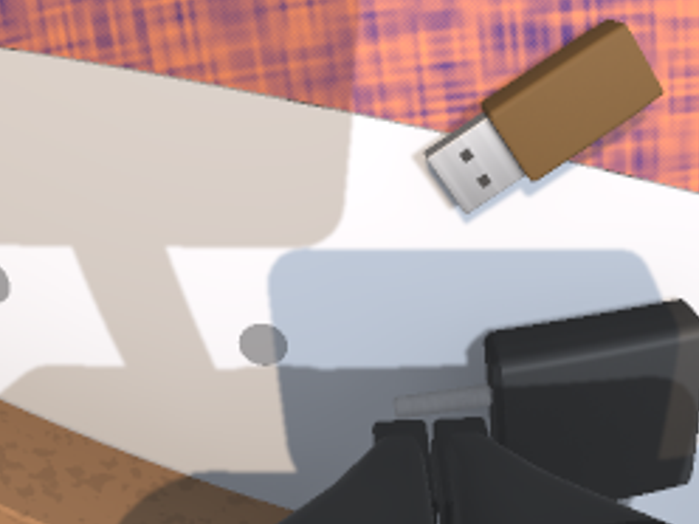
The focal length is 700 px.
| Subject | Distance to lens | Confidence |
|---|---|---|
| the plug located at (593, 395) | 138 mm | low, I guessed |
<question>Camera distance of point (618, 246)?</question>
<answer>approximately 123 mm</answer>
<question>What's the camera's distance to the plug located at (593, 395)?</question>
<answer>approximately 121 mm</answer>
